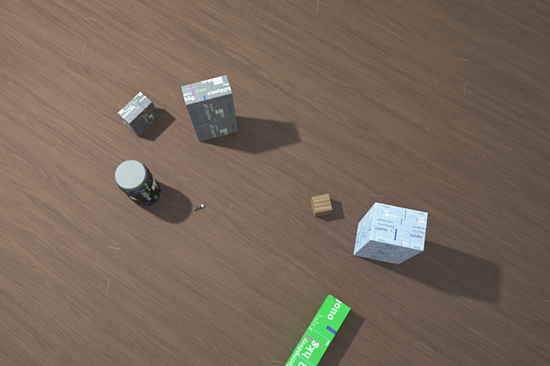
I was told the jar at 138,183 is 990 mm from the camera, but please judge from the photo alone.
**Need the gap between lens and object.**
About 871 mm.

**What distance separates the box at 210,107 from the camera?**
About 898 mm.

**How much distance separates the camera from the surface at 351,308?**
About 927 mm.

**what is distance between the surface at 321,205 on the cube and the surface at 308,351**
About 277 mm.

